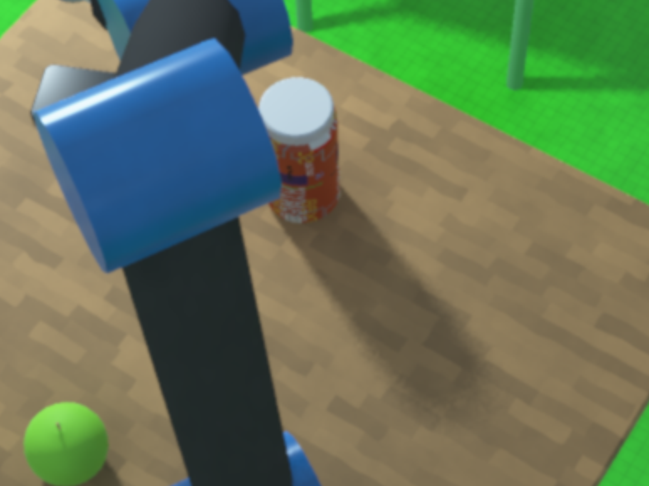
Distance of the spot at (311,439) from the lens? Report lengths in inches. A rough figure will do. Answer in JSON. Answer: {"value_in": 52}
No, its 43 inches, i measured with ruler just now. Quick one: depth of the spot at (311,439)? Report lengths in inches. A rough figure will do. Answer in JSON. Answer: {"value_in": 43}
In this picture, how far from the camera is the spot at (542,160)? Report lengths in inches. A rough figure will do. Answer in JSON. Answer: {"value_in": 48}
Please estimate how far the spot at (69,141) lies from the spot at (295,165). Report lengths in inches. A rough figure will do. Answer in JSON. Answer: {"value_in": 19}
